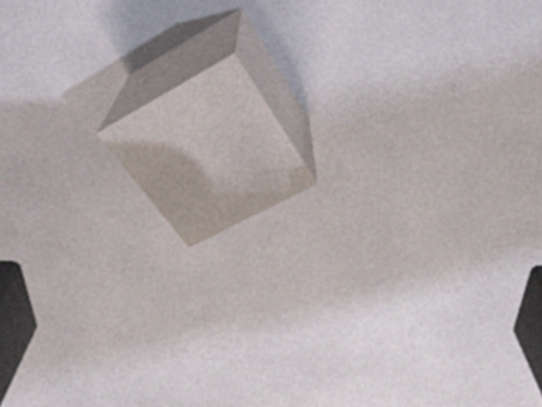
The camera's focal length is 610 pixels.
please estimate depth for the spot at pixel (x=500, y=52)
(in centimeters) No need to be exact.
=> Approx. 22 centimetres.
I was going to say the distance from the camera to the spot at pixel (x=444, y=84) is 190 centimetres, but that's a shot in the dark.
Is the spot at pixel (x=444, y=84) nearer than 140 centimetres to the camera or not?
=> Yes.
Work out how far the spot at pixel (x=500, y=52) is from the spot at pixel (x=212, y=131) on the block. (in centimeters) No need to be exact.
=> Approx. 11 centimetres.
